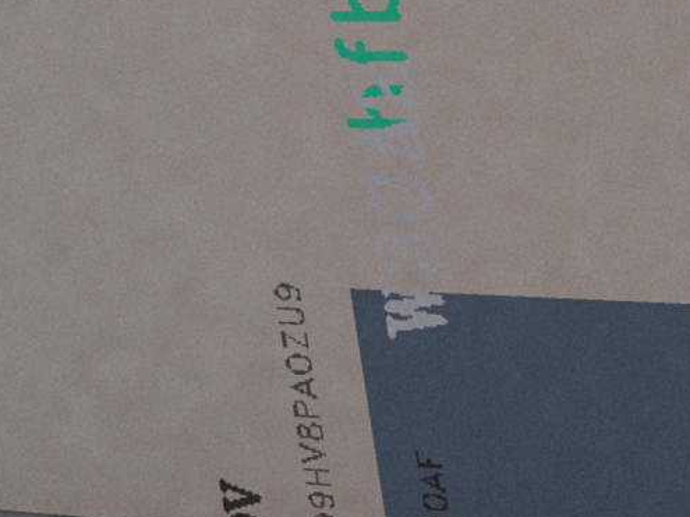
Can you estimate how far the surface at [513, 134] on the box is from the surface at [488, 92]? ~0.5 centimetres.
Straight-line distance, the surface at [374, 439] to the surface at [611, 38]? ~5.5 centimetres.
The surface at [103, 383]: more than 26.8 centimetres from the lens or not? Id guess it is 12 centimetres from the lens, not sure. Yep.
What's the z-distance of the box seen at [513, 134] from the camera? ~31 centimetres.
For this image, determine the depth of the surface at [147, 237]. ~33.3 centimetres.
